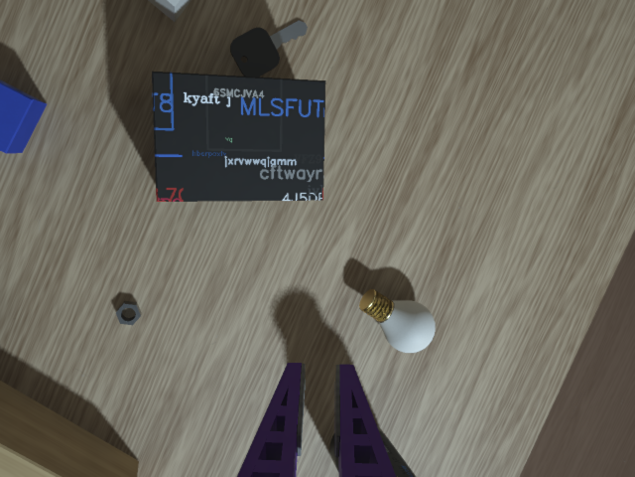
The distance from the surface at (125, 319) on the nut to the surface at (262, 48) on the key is 7 inches.
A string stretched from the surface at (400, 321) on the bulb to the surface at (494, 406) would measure 5 inches.
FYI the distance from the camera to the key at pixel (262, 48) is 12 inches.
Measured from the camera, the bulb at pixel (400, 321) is 13 inches away.
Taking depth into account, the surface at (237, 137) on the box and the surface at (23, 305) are 6 inches apart.
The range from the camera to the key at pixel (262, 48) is 12 inches.
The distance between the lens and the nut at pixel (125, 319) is 12 inches.
